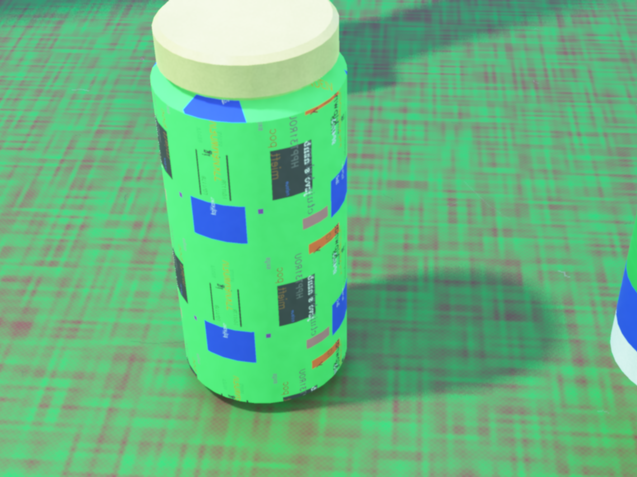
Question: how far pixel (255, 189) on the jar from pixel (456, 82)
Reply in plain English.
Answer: Around 28.5 cm.

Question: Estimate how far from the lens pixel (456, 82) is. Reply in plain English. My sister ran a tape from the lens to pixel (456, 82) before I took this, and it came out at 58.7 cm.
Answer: 58.7 cm, as you mentioned.

